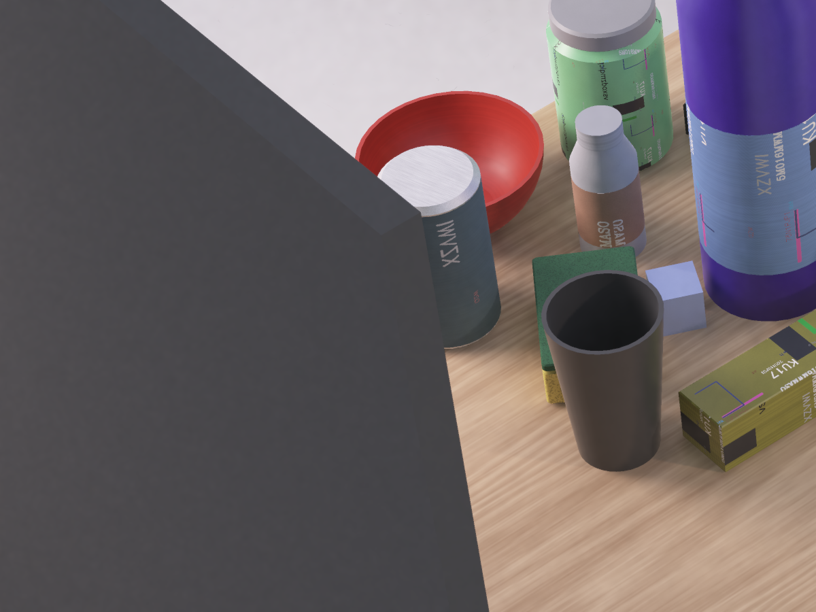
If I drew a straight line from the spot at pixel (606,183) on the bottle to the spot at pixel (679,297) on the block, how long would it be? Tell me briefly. Around 0.09 meters.
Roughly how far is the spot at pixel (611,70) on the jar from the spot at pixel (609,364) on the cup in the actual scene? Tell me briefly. Just about 0.28 meters.
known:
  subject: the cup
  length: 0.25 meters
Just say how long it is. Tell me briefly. Based on your figure, 0.25 meters.
